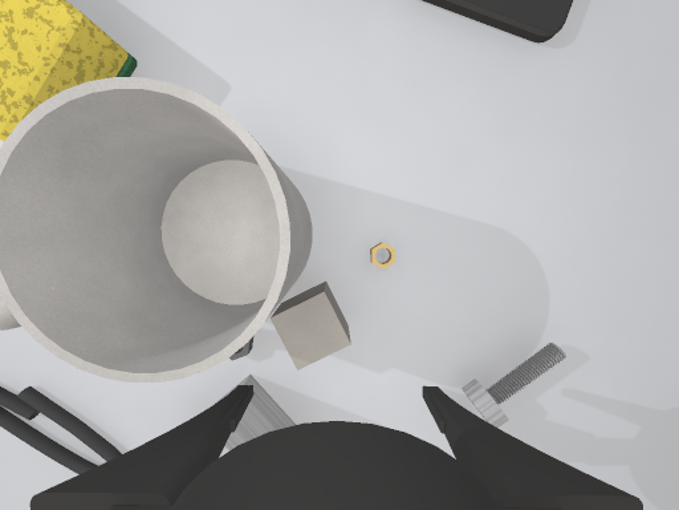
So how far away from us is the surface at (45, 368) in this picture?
16.4cm
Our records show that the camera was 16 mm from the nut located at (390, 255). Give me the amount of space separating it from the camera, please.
I think there's been a mix-up: it looks like 15.8cm, not 16 mm.
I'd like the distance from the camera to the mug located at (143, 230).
14cm
